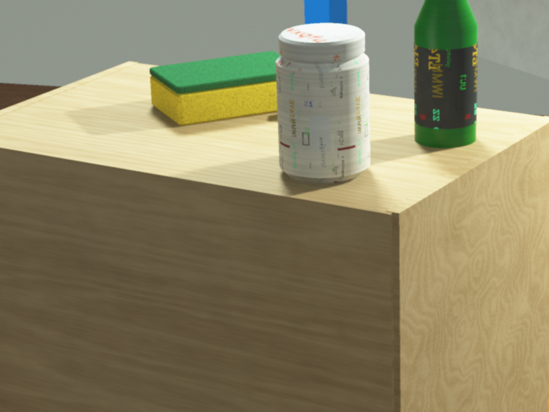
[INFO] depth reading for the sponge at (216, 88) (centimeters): 141
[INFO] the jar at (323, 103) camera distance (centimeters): 123
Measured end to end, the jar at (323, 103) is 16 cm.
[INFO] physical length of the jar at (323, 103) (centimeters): 16
